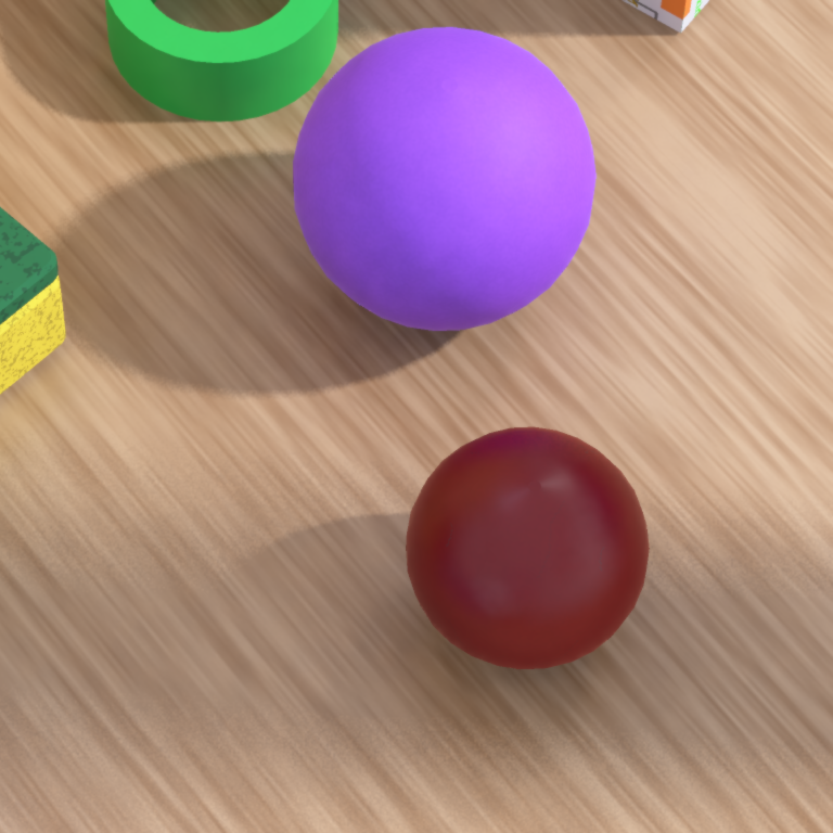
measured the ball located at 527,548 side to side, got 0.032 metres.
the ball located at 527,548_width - 0.032 metres
